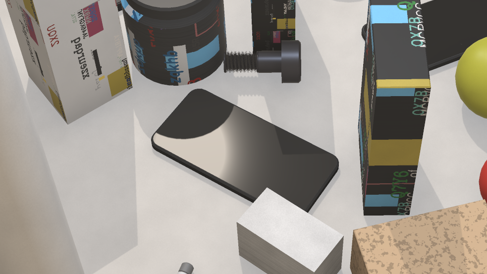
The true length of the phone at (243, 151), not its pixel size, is 0.151 meters.
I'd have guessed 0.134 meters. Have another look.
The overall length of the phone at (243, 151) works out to 0.151 meters.
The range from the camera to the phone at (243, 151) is 0.878 meters.
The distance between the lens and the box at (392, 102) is 0.731 meters.
